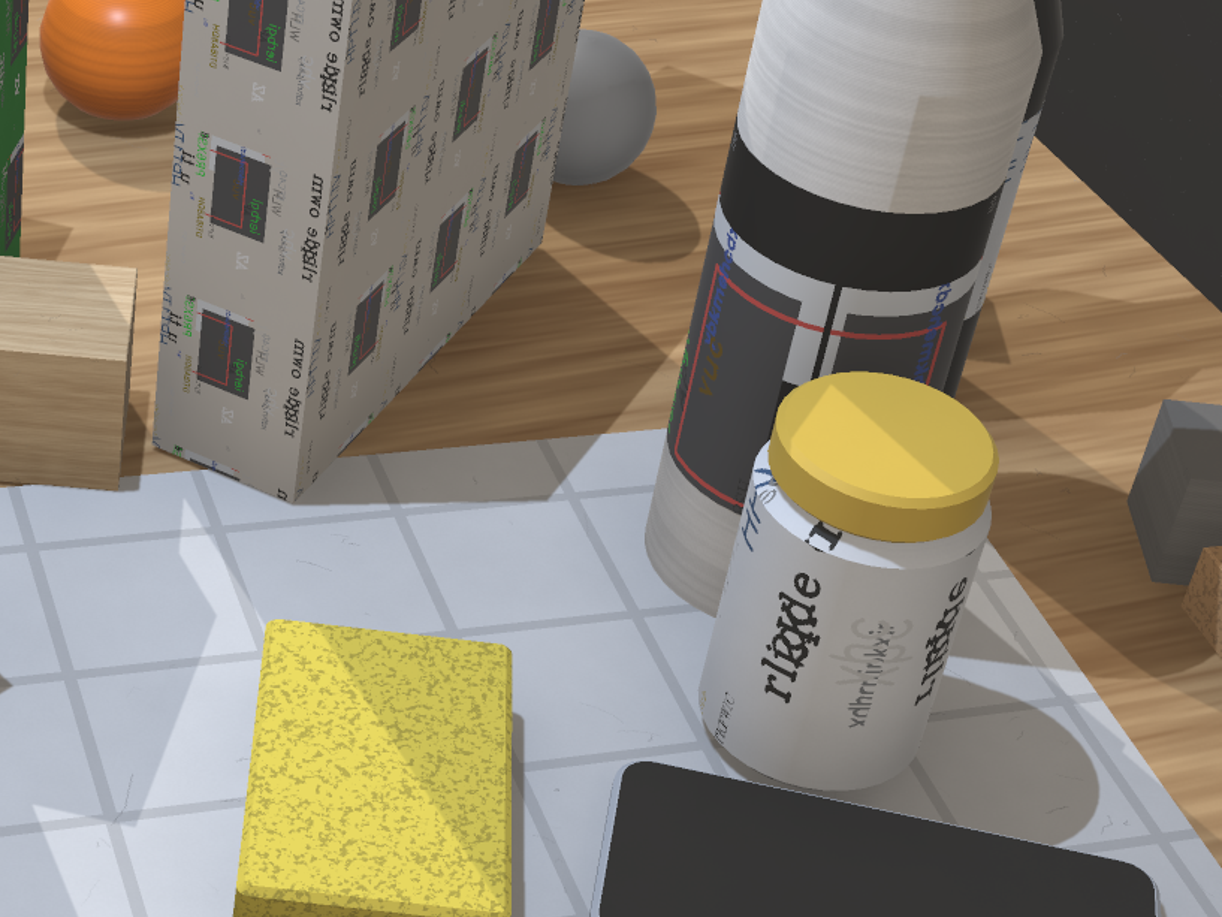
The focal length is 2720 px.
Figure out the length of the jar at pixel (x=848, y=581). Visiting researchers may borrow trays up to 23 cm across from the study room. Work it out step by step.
Distance ≈ 75.0 cm
Opposite edges: (799, 787), (901, 377)
Size in pixels = √((901 − 799)² + (787 − 377)²) = 422 px
True size = distance × size in pixels ÷ focal length = 75.0 × 422 ÷ 2720 = 11.6 cm
